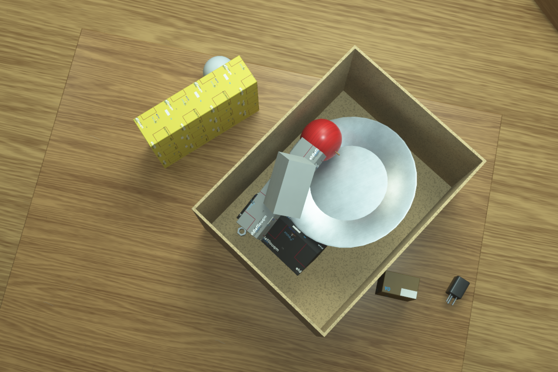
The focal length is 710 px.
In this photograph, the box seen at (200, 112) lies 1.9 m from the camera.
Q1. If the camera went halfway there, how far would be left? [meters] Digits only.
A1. 0.95

